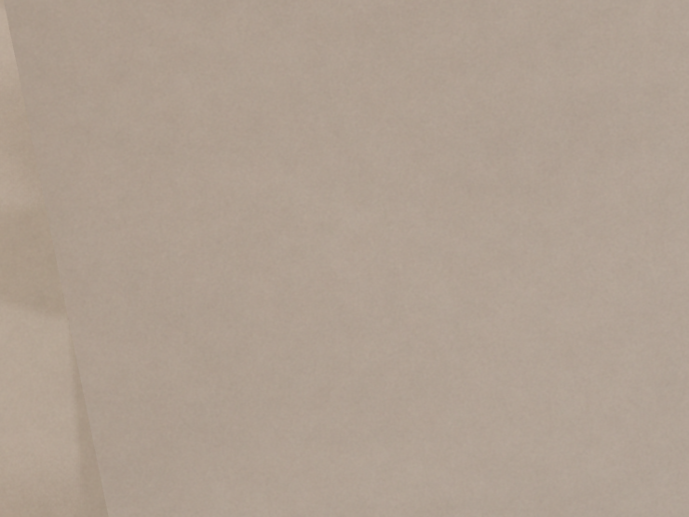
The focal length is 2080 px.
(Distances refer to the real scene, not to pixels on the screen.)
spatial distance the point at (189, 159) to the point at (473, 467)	0.18 m.
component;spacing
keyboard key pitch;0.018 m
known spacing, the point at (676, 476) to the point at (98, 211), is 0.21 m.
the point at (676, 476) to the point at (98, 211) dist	0.21 m.
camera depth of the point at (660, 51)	0.398 m.
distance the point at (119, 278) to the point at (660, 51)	0.124 m.
